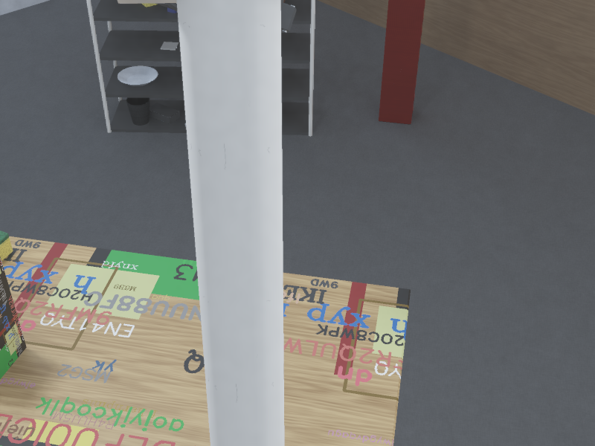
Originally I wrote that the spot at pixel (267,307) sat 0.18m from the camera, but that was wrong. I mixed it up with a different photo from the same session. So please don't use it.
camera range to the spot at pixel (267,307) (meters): 0.37
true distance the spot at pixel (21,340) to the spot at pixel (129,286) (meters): 0.146
